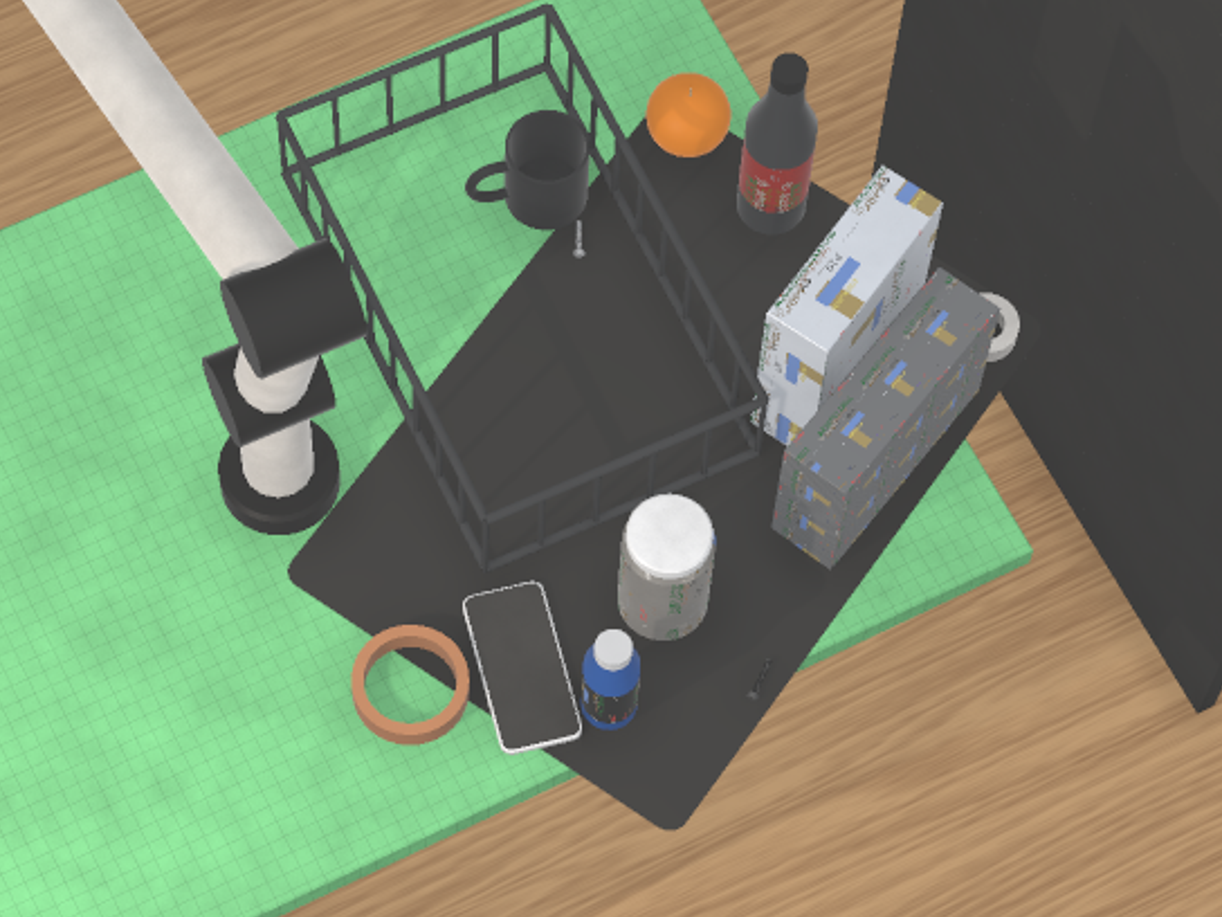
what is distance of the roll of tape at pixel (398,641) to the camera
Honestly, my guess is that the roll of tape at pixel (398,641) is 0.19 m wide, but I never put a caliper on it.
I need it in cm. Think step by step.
Real span ~ 9.5 cm
Edge pixels: (351, 685), (468, 685)
Apparent span = 468 - 351 = 117 px
Focal length ~ 3920 px
Distance = focal length * real span / apparent span = 3920 * 9.5 / 117 = 318.3 cm
